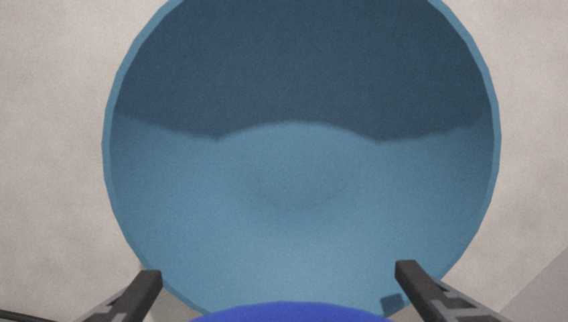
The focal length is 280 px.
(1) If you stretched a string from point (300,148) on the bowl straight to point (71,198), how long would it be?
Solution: 13.1 cm
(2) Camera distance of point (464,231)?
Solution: 12.6 cm
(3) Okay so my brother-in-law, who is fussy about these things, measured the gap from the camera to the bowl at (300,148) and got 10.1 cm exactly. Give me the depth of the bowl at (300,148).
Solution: 10.1 cm
